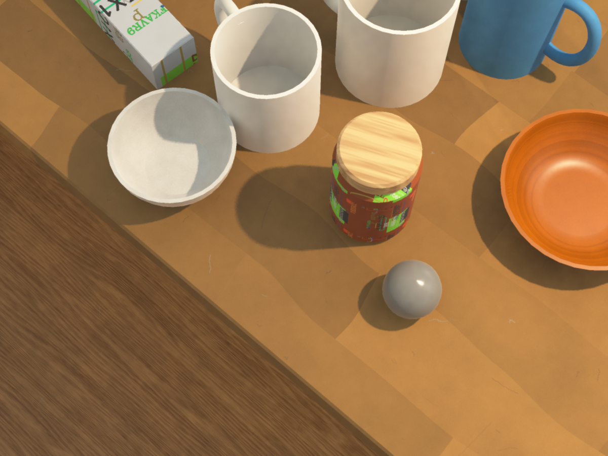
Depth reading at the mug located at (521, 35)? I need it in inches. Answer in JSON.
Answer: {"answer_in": 29}
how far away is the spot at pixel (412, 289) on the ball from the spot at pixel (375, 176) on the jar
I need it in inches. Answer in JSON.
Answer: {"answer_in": 3}
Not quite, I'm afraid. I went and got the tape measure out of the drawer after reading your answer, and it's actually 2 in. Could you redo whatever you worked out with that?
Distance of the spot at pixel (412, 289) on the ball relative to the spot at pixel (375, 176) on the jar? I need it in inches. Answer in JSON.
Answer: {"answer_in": 2}
